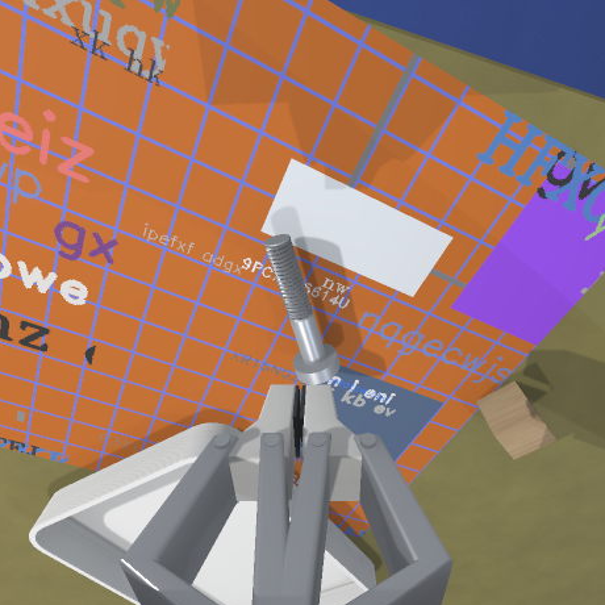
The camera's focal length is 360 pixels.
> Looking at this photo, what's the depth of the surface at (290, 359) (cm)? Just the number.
26.7
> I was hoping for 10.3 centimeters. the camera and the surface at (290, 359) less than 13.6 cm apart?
No.
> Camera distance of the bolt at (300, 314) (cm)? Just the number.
22.1
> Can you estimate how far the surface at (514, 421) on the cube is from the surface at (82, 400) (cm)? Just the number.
31.8
